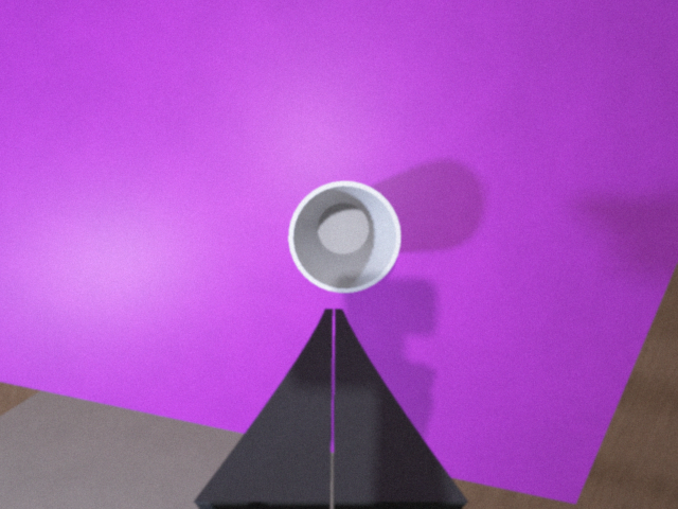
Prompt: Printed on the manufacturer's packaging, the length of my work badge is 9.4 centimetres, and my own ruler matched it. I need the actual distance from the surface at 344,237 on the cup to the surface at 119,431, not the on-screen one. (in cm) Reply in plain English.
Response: The distance is about 65.4 centimetres.

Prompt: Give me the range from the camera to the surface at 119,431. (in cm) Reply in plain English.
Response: Depth: 62.6 centimetres.

